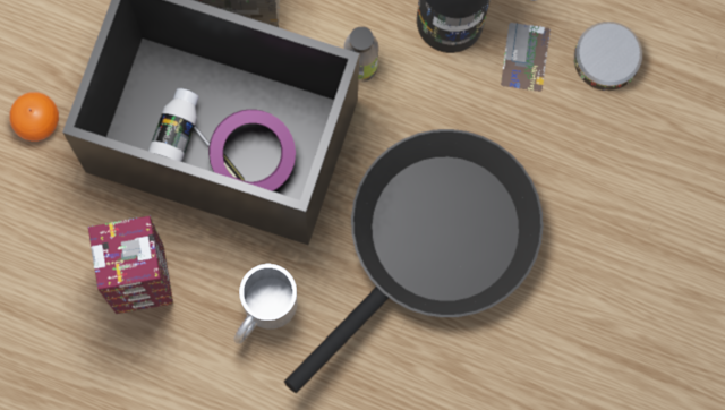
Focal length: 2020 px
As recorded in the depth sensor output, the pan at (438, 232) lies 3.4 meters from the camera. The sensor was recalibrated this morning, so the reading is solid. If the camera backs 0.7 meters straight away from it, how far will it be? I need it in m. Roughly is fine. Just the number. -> 4.1
